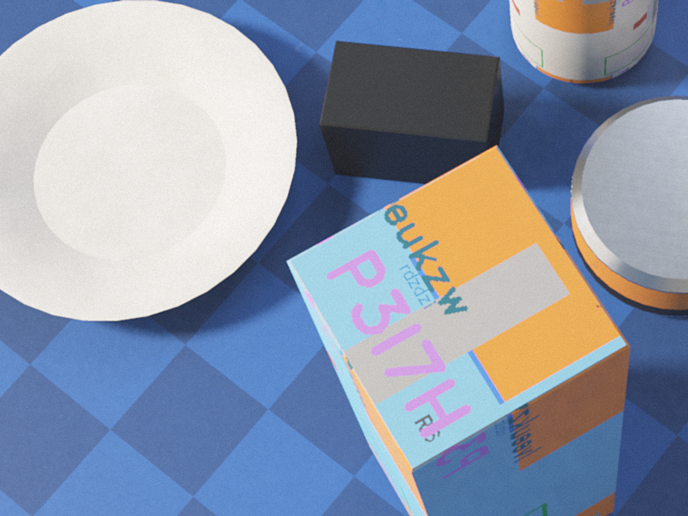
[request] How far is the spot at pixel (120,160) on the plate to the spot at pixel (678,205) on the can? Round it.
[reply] Approximately 0.24 m
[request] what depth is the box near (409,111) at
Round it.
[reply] Approximately 0.62 m
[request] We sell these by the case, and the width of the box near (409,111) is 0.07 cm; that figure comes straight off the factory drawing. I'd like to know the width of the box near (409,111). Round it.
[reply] Roughly 0.07 m. The 0.07 cm figure must have the wrong number or unit.
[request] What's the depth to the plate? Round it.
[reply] Approximately 0.67 m
